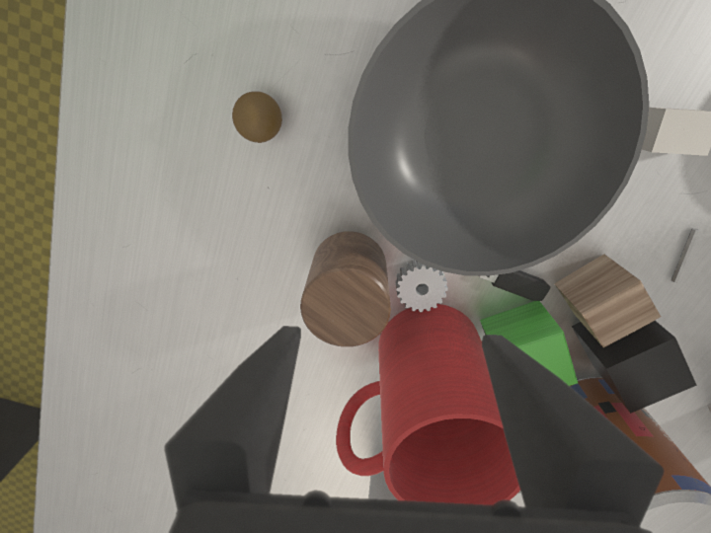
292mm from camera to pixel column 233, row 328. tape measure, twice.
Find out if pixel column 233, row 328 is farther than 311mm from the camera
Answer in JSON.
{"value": false}
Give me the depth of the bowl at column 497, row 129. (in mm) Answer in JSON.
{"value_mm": 232}
